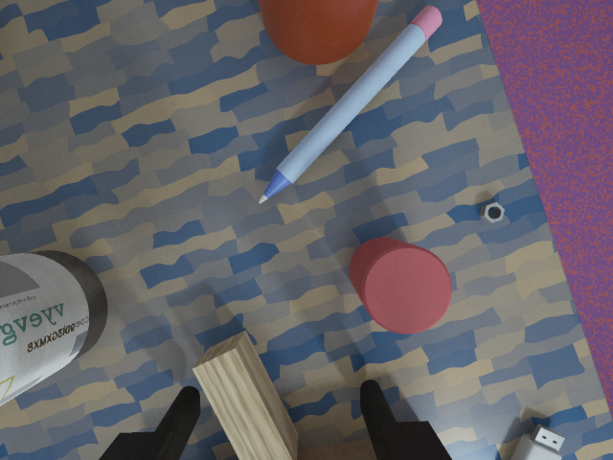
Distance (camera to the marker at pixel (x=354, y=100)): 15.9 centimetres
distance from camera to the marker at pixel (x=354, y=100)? 15.9 centimetres
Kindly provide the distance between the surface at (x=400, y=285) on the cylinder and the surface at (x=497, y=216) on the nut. 8.1 centimetres
